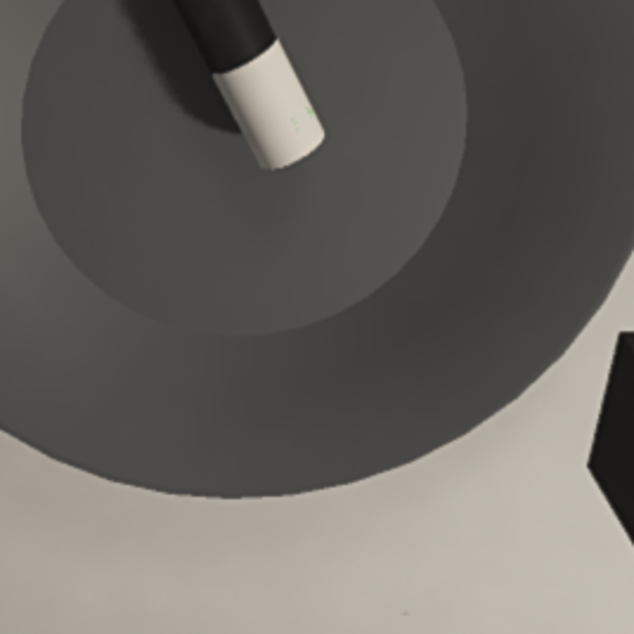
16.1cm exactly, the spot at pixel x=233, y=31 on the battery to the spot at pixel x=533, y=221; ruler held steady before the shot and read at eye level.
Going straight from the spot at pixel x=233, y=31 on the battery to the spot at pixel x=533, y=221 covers 16.1cm.
